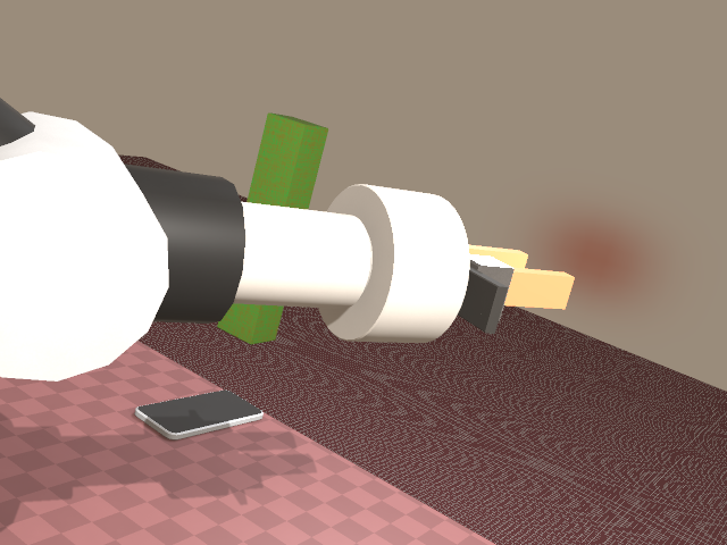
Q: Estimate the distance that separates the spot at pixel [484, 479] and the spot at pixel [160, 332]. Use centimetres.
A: Just about 133.9cm.
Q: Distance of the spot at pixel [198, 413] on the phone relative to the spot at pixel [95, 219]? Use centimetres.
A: Close to 68.5cm.
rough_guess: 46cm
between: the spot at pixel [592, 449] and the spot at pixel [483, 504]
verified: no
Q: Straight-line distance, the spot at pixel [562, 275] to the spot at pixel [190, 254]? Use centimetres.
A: It's about 20.4cm.
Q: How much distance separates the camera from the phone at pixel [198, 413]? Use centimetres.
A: About 94cm.
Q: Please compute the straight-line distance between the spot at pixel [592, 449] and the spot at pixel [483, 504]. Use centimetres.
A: About 86cm apart.
